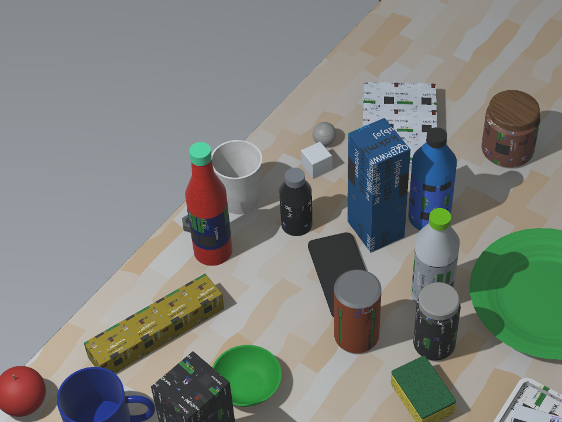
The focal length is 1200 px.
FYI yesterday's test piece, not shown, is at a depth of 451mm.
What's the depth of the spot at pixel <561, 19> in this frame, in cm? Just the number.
217

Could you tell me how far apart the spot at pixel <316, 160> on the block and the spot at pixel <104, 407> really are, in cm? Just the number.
52

